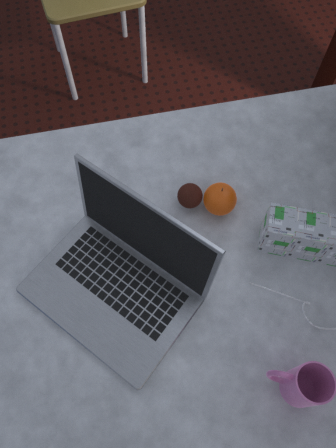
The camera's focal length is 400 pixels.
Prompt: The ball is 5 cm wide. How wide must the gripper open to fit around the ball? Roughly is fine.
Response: 5 cm

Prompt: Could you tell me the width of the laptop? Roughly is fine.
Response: 29 cm

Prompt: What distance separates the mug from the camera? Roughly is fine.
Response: 68 cm

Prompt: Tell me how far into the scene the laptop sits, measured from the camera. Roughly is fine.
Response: 75 cm

